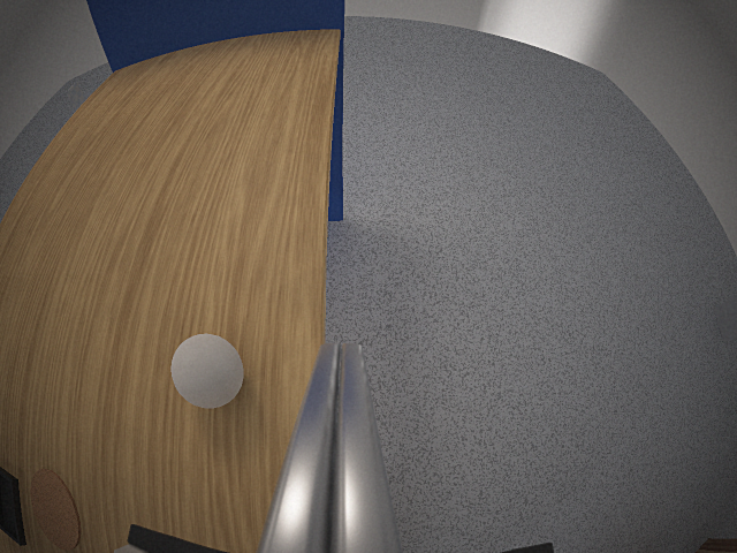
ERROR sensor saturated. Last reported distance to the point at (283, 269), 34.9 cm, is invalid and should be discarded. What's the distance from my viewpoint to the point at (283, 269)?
27.9 cm.

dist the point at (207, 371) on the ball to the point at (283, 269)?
12.5 cm.

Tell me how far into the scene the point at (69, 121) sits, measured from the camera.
43.4 cm.

